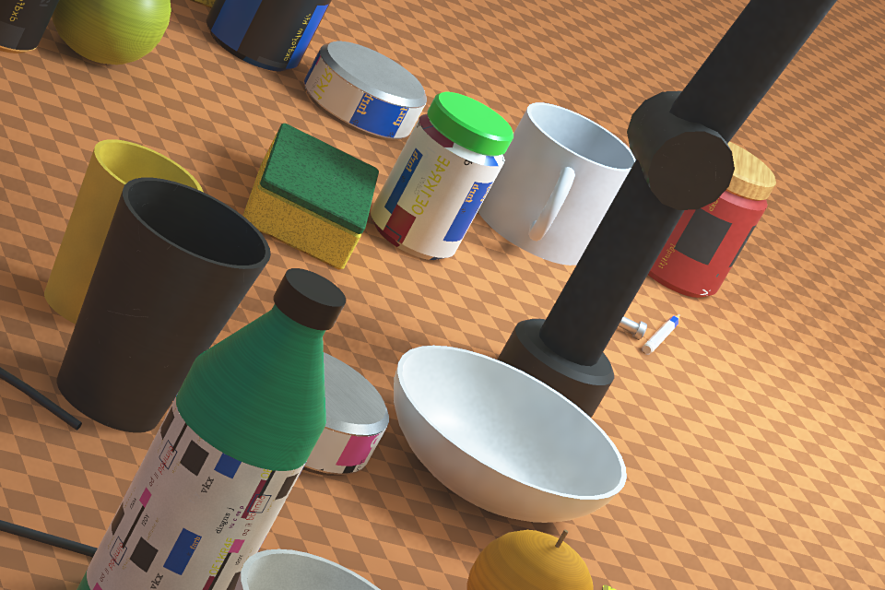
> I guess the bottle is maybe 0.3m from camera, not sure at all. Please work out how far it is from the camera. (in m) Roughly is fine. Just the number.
1.3
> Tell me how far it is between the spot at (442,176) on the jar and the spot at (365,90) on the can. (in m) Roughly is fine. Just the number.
0.2
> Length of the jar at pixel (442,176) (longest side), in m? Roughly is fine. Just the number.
0.1
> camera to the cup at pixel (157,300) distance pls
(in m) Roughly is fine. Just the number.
1.5
